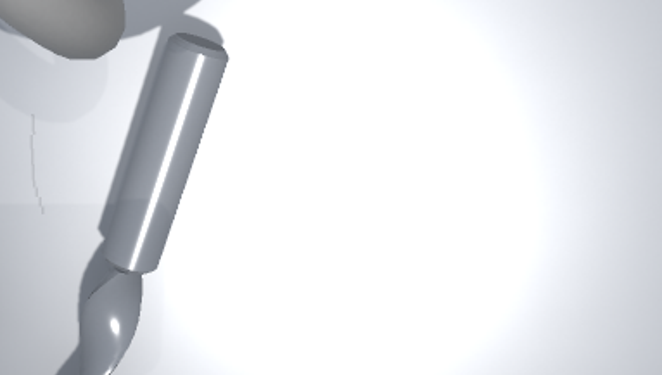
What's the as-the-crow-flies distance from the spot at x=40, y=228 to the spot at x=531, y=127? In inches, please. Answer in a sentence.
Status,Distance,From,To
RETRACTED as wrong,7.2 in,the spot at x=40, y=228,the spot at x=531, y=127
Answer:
The distance from the spot at x=40, y=228 to the spot at x=531, y=127 is 3.9 in.
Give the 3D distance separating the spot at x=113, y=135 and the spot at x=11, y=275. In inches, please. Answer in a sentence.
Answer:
A string stretched from the spot at x=113, y=135 to the spot at x=11, y=275 would measure 1.4 in.
